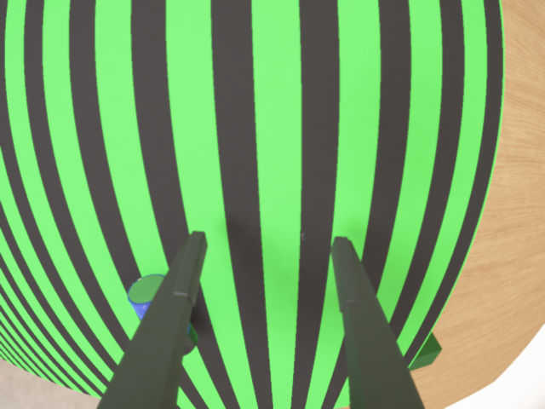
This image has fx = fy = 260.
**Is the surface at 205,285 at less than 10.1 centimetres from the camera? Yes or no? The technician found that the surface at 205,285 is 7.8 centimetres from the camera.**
Yes

